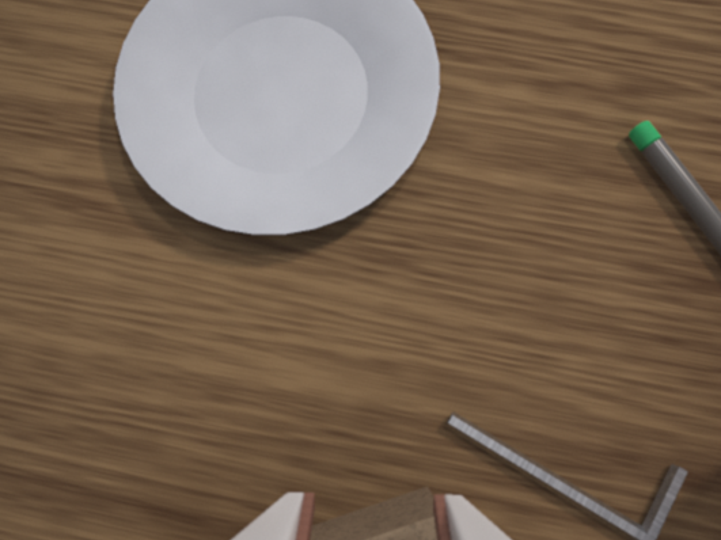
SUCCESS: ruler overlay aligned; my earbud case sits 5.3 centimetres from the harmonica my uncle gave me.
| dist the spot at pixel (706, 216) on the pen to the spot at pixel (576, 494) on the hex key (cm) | 12.5 |
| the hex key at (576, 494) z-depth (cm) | 22.2 |
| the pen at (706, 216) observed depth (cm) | 24.2 |
